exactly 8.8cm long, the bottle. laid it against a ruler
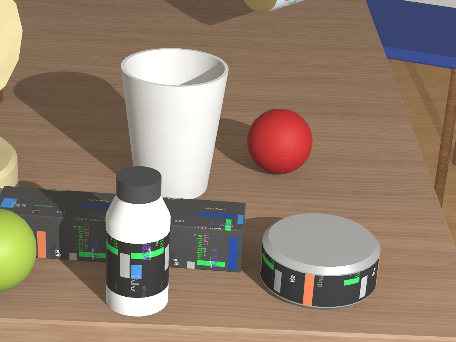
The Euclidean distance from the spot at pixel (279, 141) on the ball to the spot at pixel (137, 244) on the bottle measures 20cm.
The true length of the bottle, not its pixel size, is 8.8cm.
